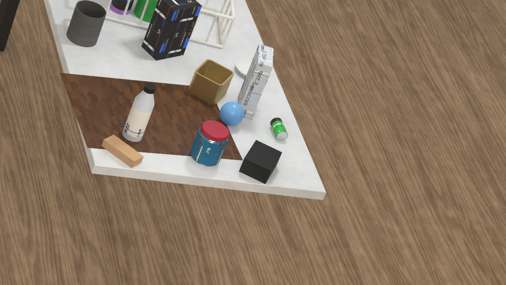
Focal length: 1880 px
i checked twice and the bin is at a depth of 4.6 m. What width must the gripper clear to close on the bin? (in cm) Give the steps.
Depth = 460.0 cm (your figure)
Opposite edges: (194, 73), (227, 90)
Apparent size = √((227 - 194)² + (90 - 73)²) = 37 px
Real size = depth × apparent size / focal length = 460.0 × 37 / 1880 = 9.1 cm
